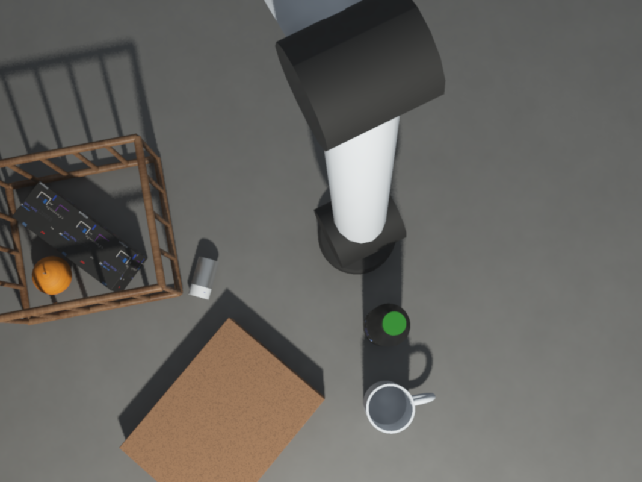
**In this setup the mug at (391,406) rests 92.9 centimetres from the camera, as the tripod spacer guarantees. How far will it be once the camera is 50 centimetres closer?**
42.9 centimetres

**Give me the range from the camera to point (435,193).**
96.3 centimetres

